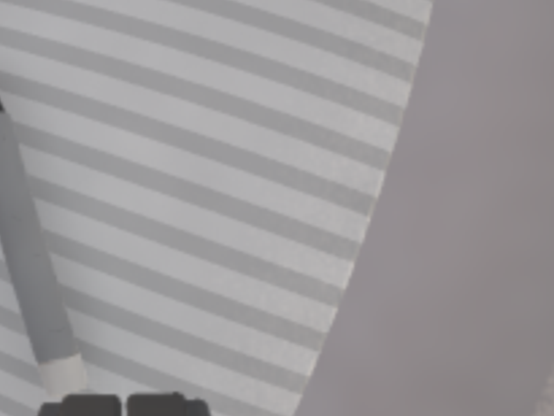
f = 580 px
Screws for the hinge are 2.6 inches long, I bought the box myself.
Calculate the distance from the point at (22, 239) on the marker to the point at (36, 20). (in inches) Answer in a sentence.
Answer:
The Euclidean distance from the point at (22, 239) on the marker to the point at (36, 20) measures 3.4 inches.
